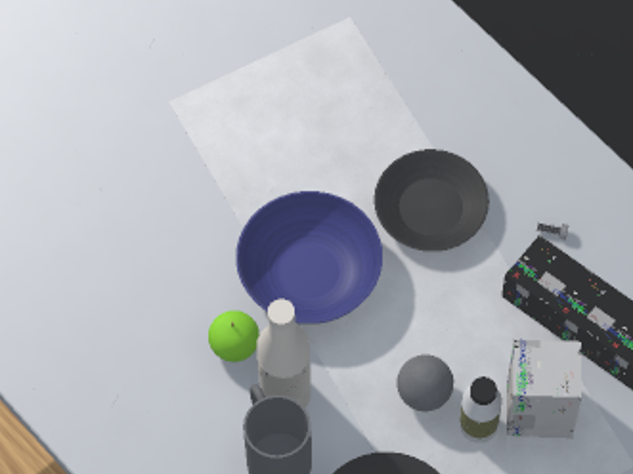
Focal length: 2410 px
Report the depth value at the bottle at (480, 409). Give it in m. Roughly 2.74 metres from the viewpoint.
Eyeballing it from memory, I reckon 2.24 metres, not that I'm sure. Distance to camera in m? About 2.74 metres from the camera.
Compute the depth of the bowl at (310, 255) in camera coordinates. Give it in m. Estimated at 2.92 metres.
